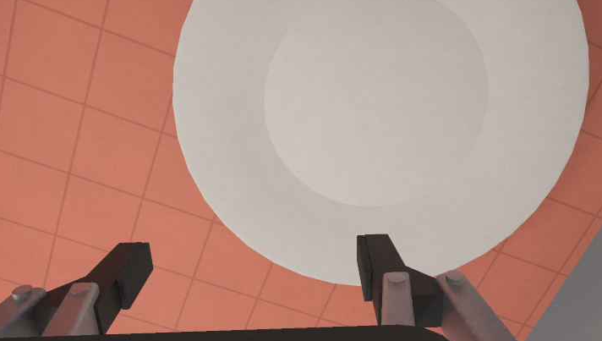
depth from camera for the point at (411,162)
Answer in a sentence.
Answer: The point at (411,162) sits about 0.324 metres away.
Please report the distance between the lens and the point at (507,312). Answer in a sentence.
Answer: The depth is 0.375 metres.
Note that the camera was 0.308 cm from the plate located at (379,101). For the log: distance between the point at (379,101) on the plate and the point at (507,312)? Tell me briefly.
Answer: Looks like 0.216 metres.
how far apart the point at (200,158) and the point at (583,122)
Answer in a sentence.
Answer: I'd say 0.272 metres.
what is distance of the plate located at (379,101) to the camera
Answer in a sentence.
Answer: 0.308 cm can't be right. It looks like about 0.308 metres.
